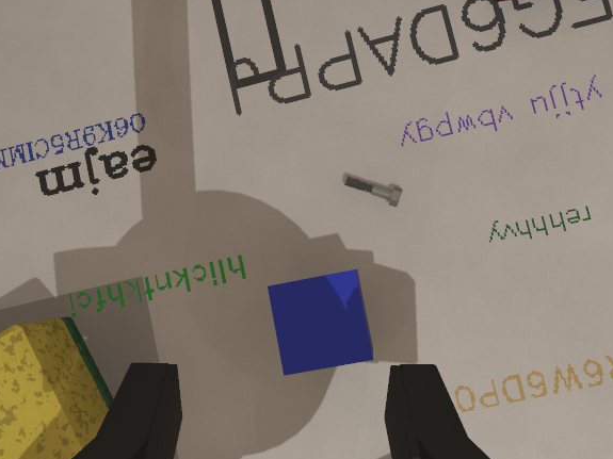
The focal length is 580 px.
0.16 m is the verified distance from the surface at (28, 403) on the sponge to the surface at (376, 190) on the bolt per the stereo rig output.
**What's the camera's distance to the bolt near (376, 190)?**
Depth: 0.246 m.

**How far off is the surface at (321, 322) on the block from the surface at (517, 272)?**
0.088 m

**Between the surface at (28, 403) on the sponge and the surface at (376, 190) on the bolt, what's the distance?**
I get 0.16 m.

